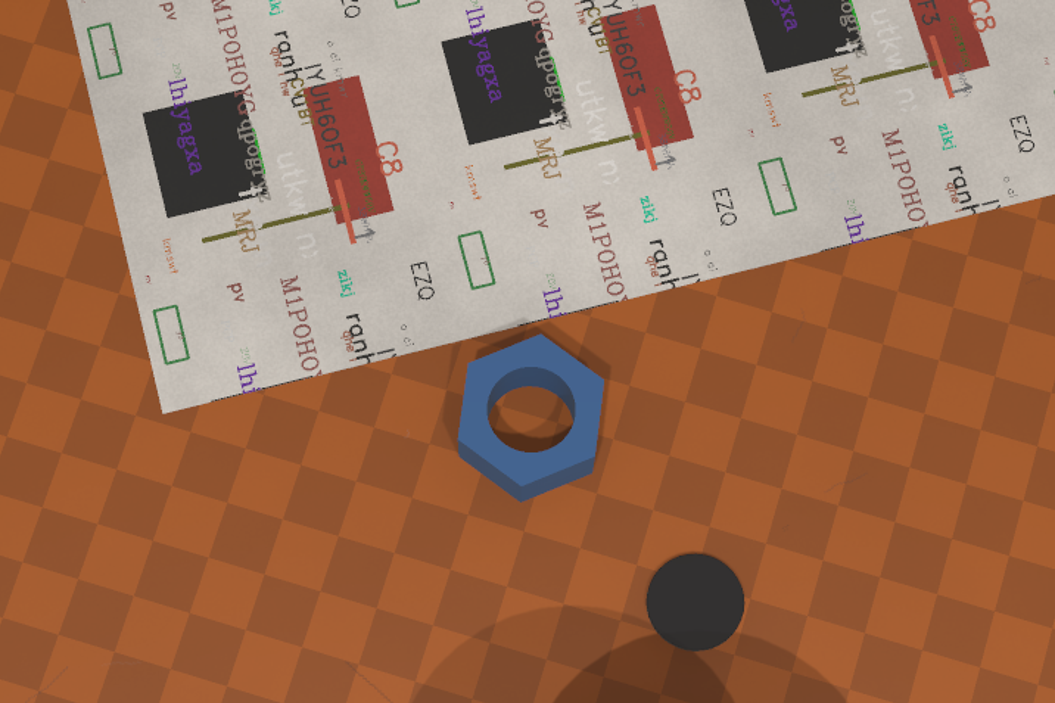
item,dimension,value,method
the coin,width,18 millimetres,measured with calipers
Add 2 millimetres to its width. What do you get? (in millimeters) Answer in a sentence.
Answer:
It works out to 20 millimetres.
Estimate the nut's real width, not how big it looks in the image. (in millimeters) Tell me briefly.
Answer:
26 millimetres wide.
